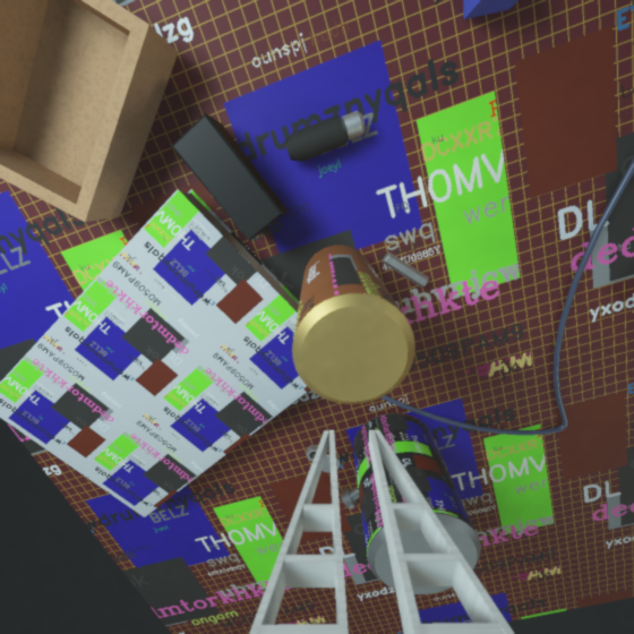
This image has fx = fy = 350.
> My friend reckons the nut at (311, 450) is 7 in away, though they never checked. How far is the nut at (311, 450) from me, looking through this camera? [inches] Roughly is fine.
About 13 in
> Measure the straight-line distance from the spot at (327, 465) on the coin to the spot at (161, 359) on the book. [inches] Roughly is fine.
About 7 in
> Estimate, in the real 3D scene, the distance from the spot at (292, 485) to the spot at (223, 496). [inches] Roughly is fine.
About 3 in
